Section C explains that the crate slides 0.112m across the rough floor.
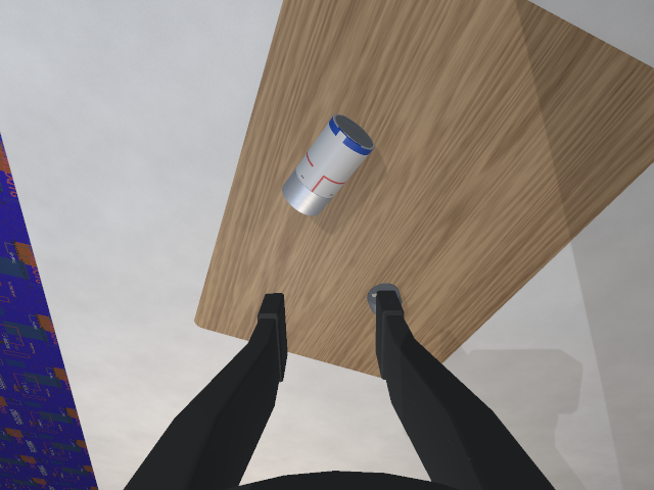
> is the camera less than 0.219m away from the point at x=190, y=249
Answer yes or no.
No
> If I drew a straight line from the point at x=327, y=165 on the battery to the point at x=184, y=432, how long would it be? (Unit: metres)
0.142m
